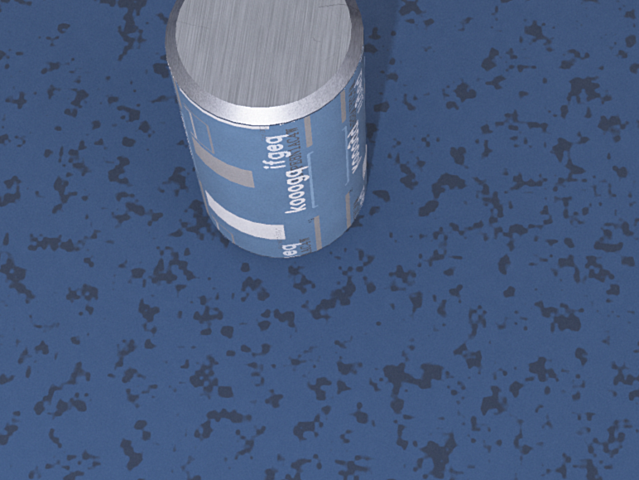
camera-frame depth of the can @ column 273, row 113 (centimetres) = 49
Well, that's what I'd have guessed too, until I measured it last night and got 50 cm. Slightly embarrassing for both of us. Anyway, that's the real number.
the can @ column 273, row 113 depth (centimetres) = 50
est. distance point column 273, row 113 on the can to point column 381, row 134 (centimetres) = 14
